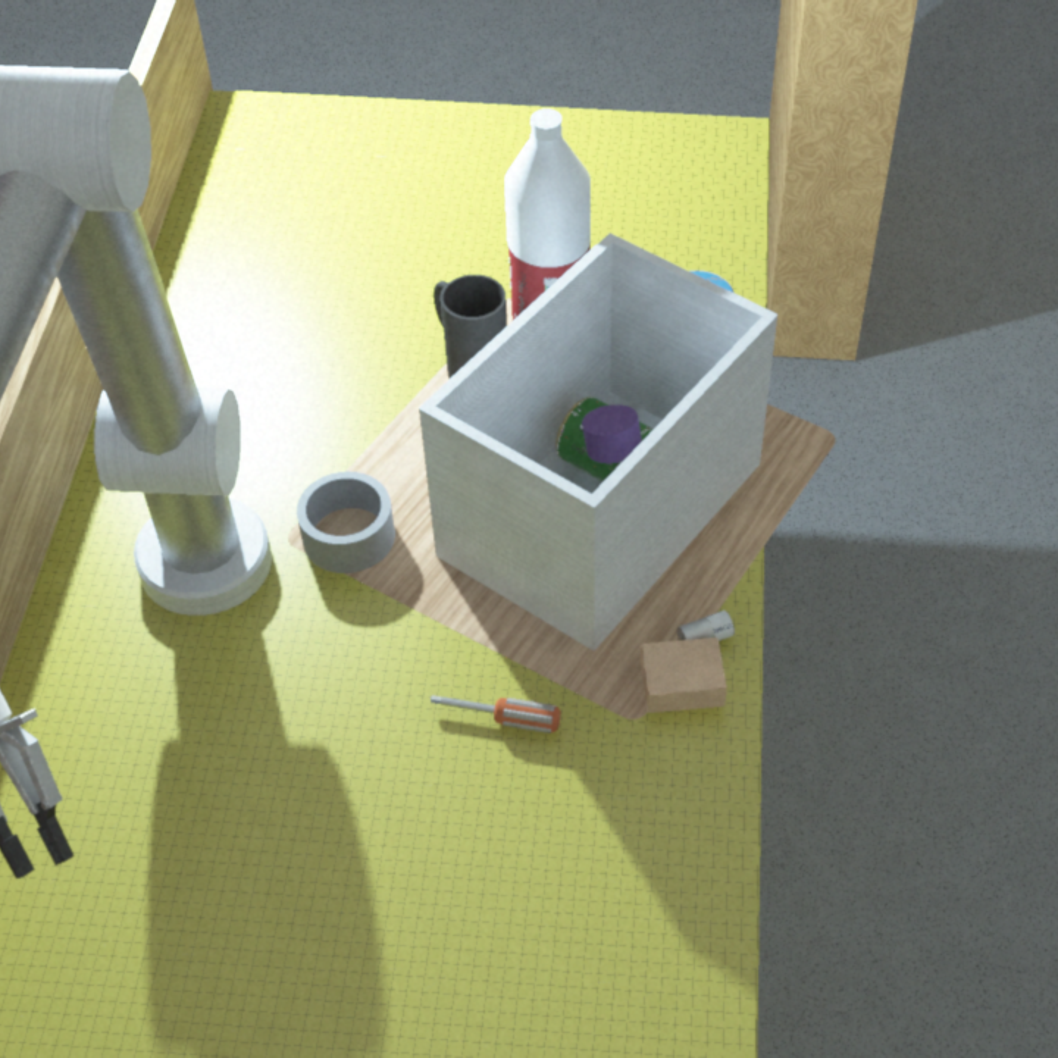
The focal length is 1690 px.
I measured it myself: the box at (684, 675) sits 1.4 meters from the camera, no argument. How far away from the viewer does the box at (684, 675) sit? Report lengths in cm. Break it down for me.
Distance from the camera = 140.0 cm, as given
There's nothing to calculate: the depth is 140.0 cm.
